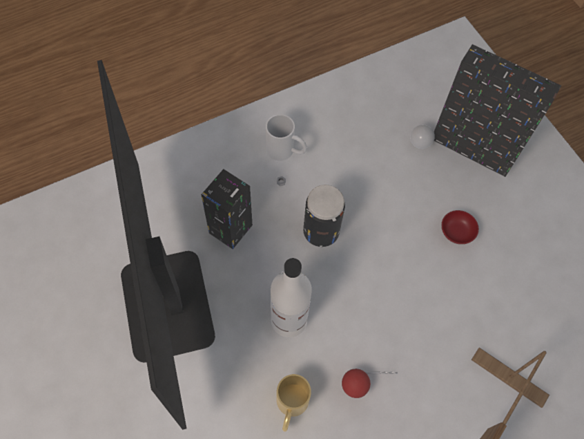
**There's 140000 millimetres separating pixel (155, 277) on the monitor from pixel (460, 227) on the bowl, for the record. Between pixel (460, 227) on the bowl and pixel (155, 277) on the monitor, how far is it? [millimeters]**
It looks closer to 699 millimetres, so I'd double-check that 140000 millimetres.

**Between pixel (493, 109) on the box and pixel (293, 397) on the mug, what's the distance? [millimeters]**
722 millimetres

